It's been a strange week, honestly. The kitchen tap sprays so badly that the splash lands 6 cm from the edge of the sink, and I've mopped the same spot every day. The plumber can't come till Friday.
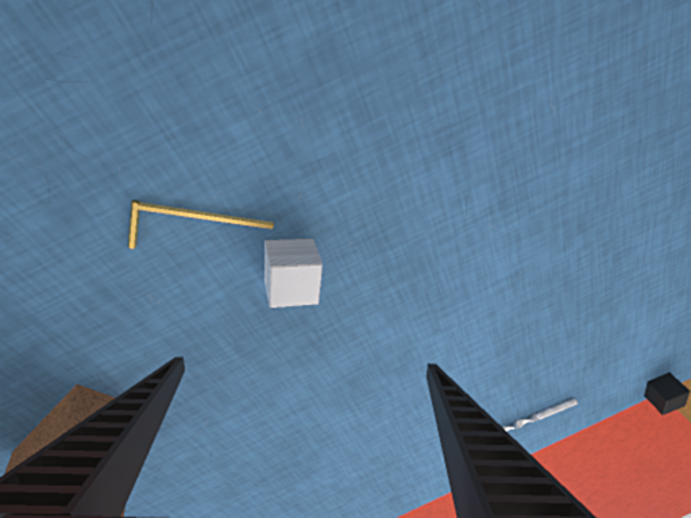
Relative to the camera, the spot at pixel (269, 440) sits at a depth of 35 cm.
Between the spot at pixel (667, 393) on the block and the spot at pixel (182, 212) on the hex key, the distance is 46 cm.
